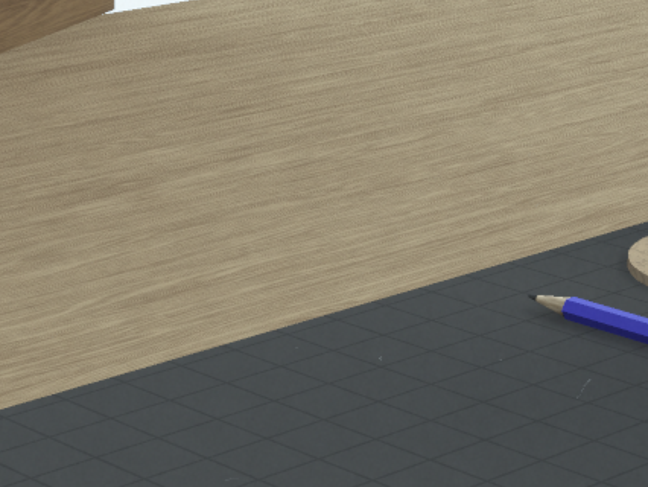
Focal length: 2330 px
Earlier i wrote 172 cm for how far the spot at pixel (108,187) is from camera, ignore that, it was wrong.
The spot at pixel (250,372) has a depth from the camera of 75 cm.
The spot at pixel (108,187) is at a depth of 444 cm.
